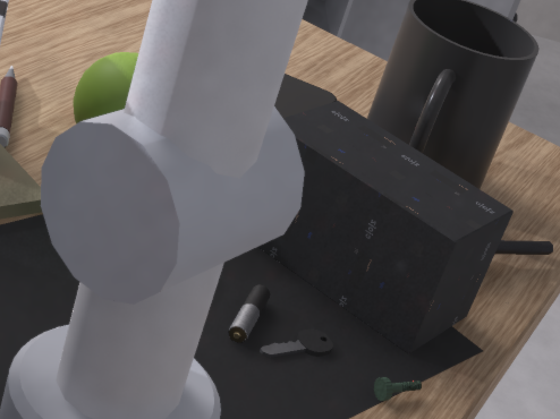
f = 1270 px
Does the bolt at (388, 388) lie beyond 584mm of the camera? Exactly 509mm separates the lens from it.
No
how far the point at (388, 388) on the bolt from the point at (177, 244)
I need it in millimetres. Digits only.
177
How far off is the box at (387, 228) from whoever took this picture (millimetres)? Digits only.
536
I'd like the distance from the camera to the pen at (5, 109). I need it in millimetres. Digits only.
609
